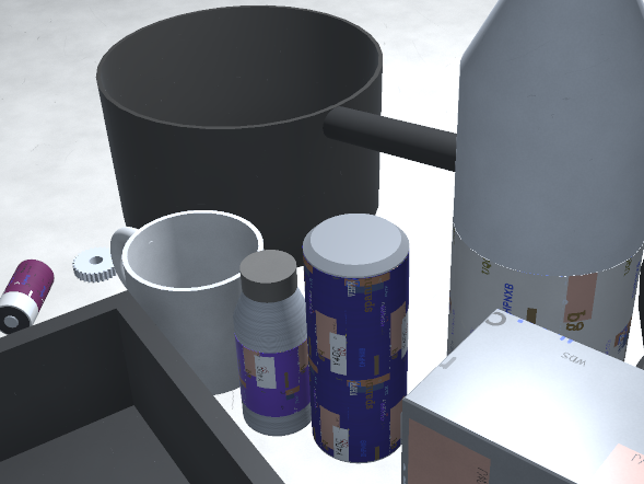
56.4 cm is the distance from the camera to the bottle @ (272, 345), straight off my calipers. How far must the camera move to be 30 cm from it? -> 26.4 cm
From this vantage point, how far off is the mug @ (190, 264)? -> approximately 67.3 cm
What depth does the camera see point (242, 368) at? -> approximately 58.5 cm
